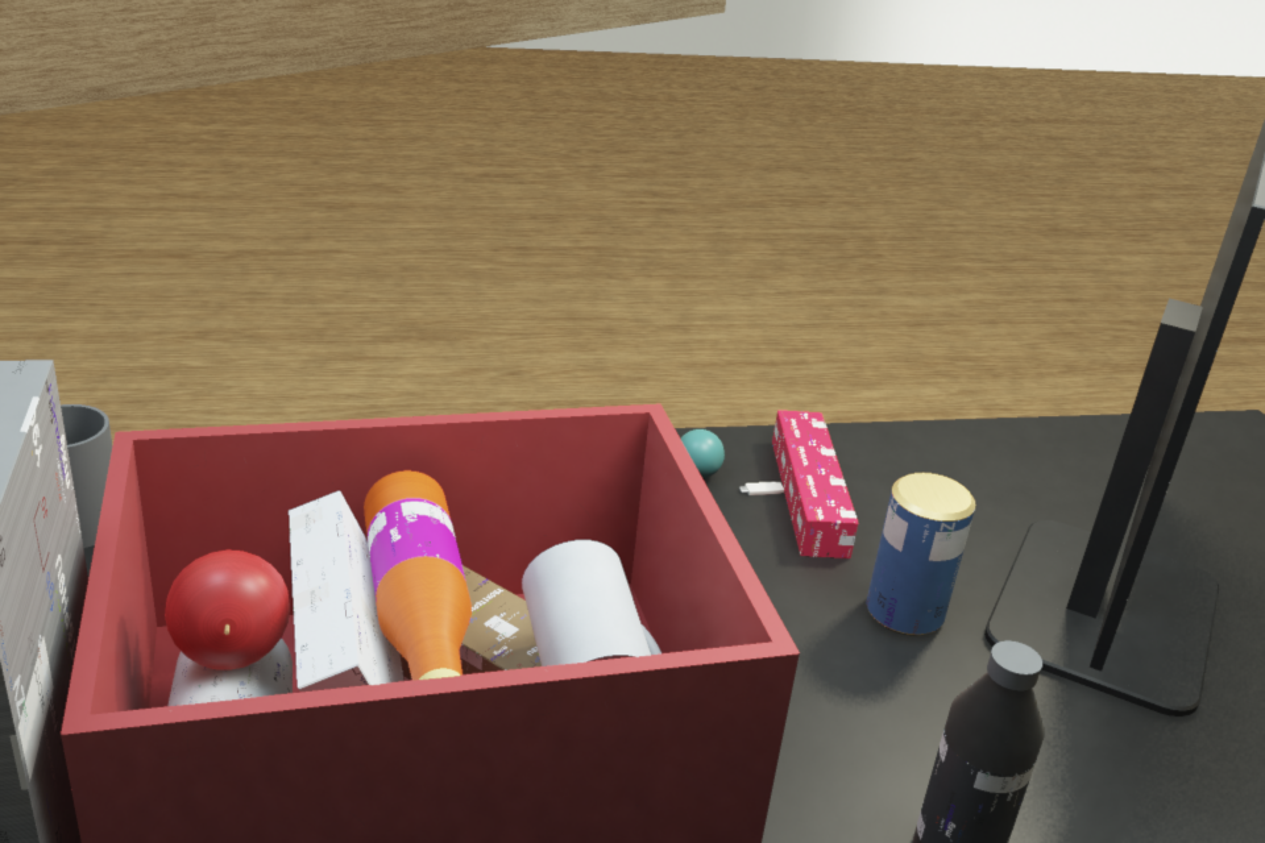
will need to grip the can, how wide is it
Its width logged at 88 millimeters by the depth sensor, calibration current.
The stated value is 88 millimeters.
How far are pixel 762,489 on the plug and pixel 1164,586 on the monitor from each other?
Straight line: 500 millimeters.
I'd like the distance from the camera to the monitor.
Depth: 1497 millimeters.
